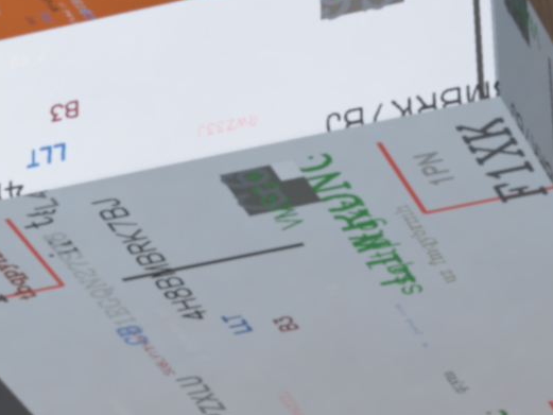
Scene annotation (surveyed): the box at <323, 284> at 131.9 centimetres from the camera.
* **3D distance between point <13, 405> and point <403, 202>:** 39.3 centimetres
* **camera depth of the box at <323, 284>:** 131.9 centimetres
